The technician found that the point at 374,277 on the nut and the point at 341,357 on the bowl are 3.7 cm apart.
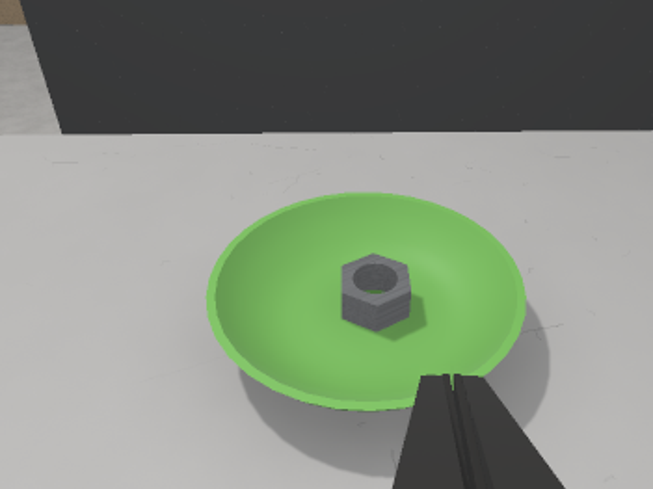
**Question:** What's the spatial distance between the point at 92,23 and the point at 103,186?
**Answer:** 43.3 cm.

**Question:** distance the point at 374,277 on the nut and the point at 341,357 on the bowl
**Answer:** 3.7 cm.

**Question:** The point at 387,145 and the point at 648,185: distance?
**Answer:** 14.2 cm.

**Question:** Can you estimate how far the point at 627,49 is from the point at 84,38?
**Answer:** 62.1 cm.

